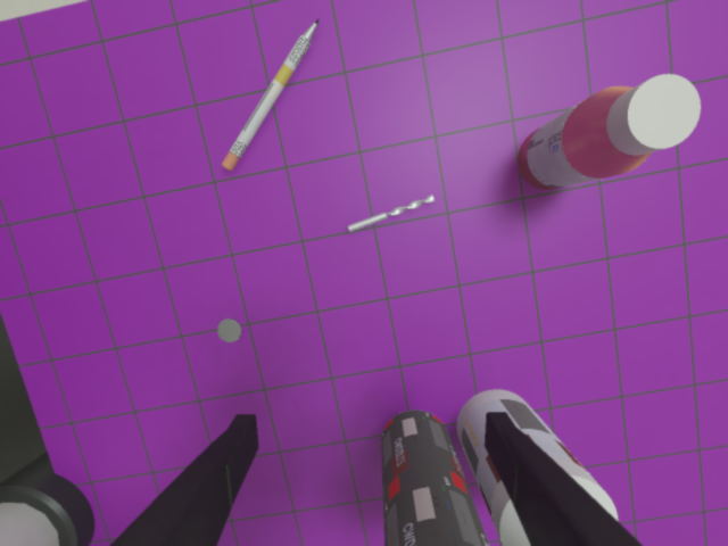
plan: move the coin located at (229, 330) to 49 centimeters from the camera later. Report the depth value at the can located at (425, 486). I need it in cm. 18 centimeters
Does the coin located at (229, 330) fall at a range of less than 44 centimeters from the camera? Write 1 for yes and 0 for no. 1
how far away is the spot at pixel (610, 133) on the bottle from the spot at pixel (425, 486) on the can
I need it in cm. 20 centimeters
